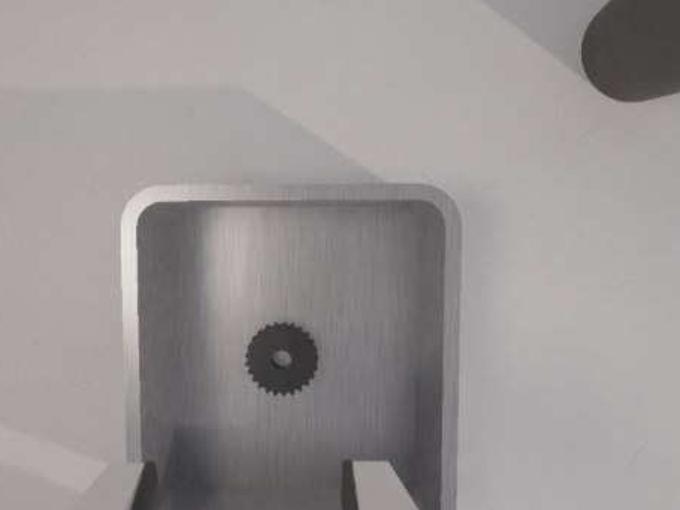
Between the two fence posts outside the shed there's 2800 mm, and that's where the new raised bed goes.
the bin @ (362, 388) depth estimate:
232 mm
